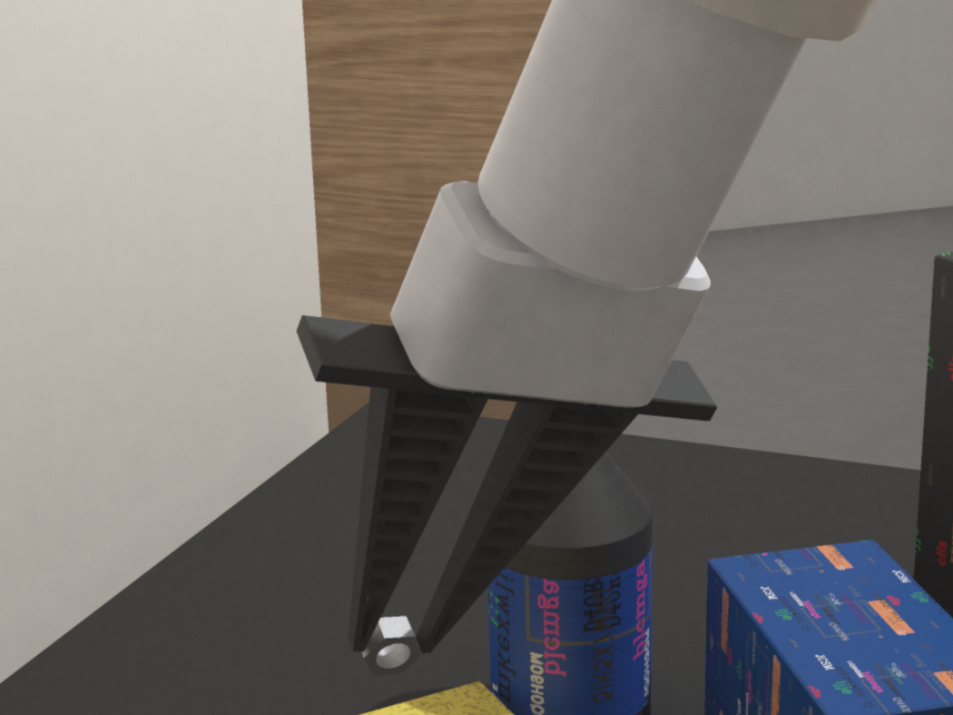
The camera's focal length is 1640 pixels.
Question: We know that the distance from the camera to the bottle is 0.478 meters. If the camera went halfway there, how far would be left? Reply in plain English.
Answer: That would be 0.239 meters.

